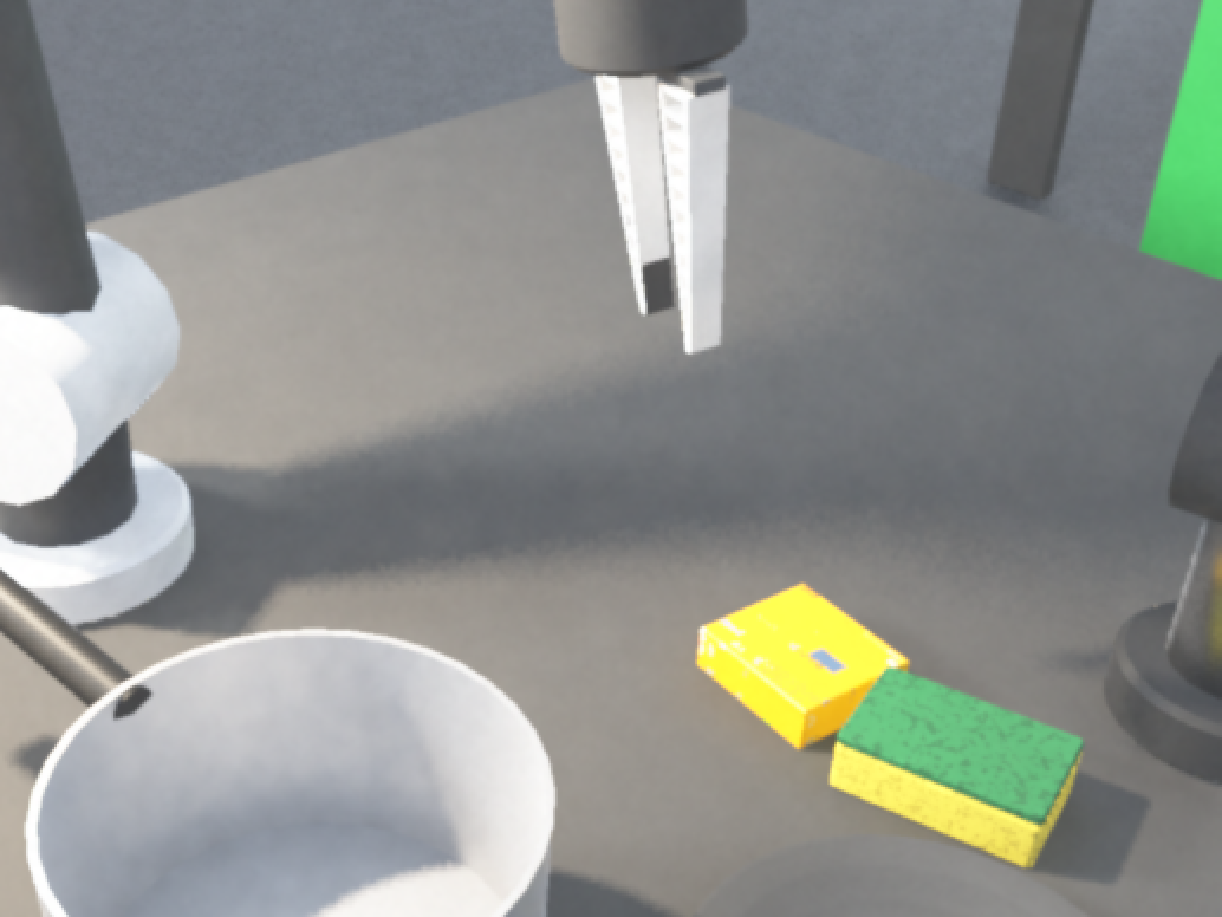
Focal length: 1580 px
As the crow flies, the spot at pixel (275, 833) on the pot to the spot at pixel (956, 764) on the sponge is 320 millimetres.
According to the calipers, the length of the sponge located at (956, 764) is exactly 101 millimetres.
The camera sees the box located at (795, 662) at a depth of 810 millimetres.
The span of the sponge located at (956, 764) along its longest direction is 101 millimetres.
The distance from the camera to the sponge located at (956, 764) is 736 millimetres.
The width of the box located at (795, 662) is 80 millimetres.
